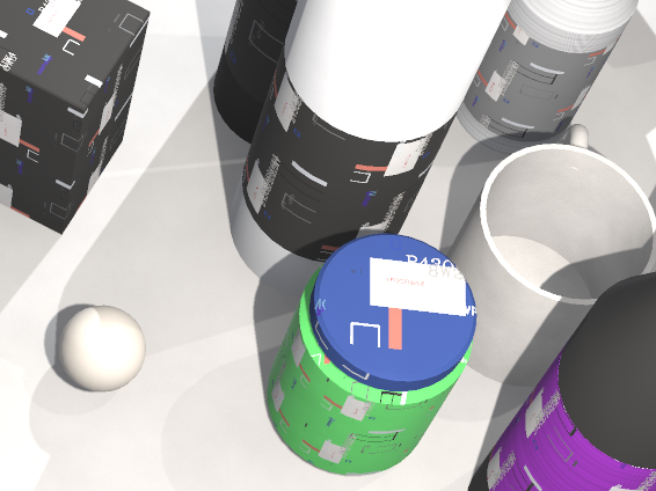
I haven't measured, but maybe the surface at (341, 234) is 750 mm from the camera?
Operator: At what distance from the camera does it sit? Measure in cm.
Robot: Estimated at 95.3 centimetres.
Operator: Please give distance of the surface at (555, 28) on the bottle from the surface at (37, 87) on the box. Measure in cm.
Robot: About 26.8 centimetres.
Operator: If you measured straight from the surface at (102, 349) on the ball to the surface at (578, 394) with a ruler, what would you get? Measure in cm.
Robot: It comes to 24 centimetres.
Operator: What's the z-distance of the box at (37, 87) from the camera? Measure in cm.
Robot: Roughly 90 centimetres from the viewpoint.
